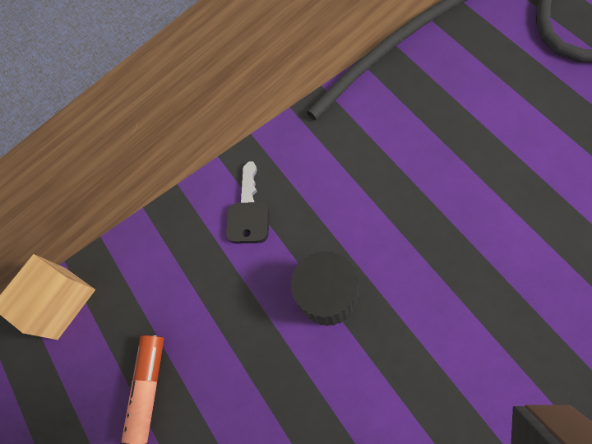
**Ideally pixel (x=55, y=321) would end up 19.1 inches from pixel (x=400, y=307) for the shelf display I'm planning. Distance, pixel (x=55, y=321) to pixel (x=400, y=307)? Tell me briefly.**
Roughly 6.2 inches.

